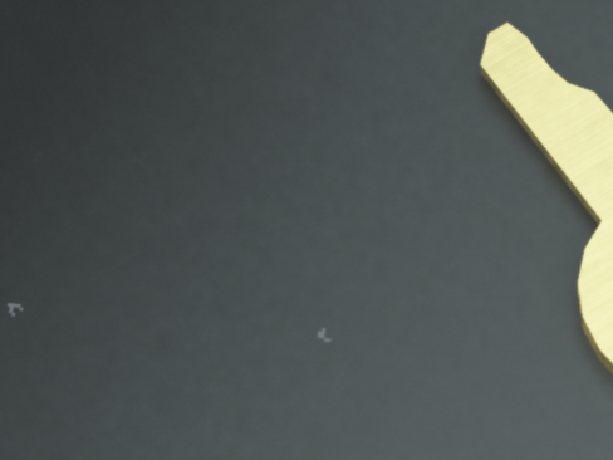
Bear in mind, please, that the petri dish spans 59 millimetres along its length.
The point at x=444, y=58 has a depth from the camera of 213 millimetres.
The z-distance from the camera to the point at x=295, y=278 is 203 millimetres.
